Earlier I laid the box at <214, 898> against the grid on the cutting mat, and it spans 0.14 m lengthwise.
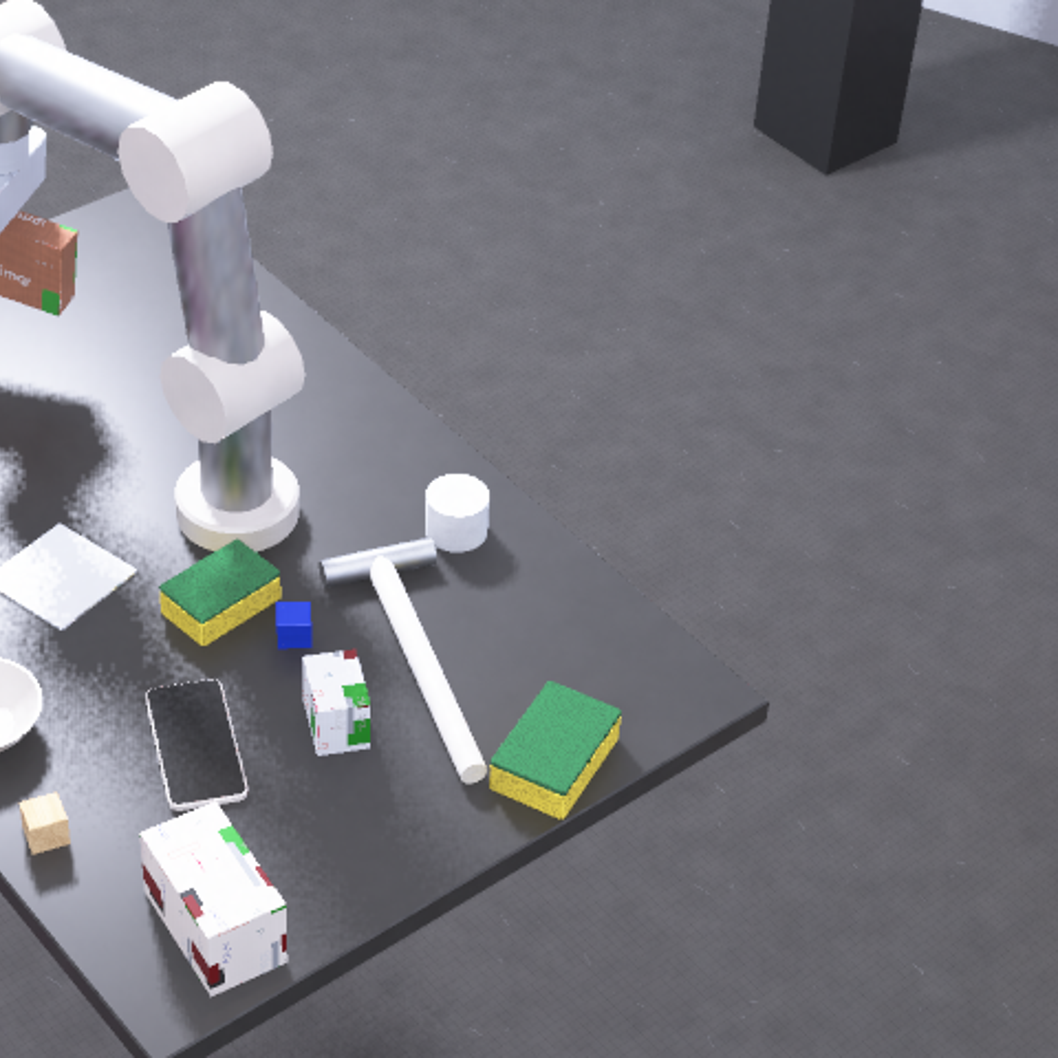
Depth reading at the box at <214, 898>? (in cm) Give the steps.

Real size: about 14.0 cm (as stated)
Edge pixels: (167, 823), (262, 972)
Size in the image = sqrt((262 - 167)^2 + (972 - 823)^2) = 177 px
Focal length: about 2490 px
Depth = focal length * real size / size in the image = 2490 * 14.0 / 177 = 196.9 cm
